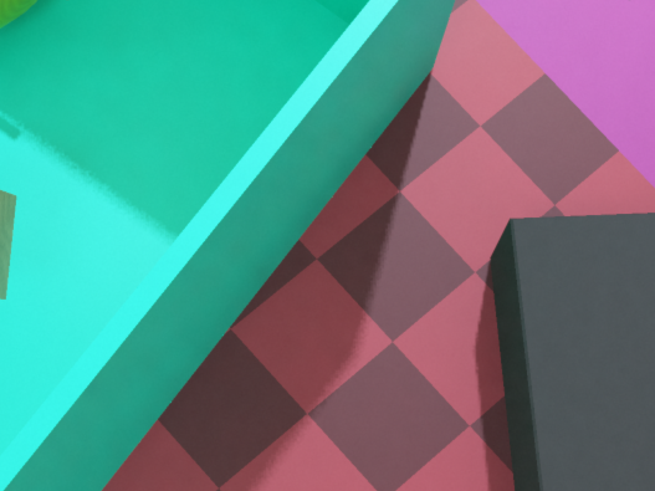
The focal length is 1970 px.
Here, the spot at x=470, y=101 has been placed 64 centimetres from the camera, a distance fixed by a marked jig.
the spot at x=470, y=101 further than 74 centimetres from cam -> no
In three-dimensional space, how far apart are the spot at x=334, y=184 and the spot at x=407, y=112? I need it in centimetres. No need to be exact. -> 4 centimetres
